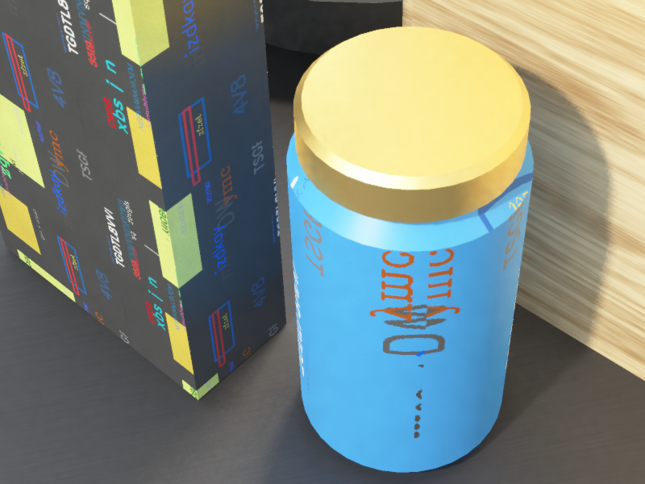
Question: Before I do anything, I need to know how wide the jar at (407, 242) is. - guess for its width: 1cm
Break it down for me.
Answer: Distance ≈ 32.4 cm
Endpoints: (292, 249), (522, 249)
Size in pixels = 522 − 292 = 230 px
Focal length ≈ 1300 px
Real size = distance × size in pixels ÷ focal length = 32.4 × 230 ÷ 1300 = 5.7 cm
